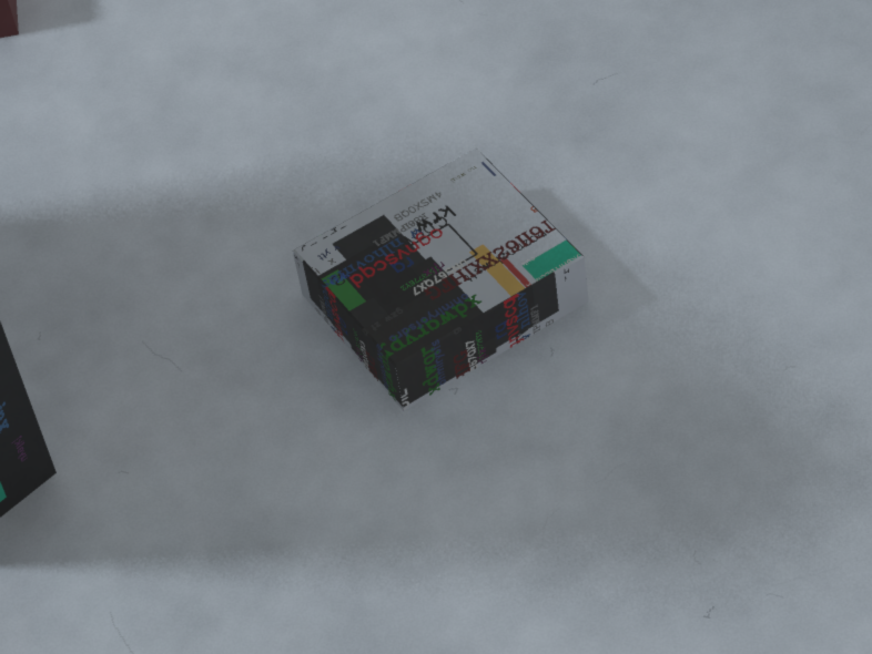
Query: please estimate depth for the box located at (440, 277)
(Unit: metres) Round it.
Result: ~0.94m.
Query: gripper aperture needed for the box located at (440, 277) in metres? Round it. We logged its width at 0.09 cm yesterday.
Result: Roughly 0.09m. The 0.09 cm figure must have the wrong number or unit.
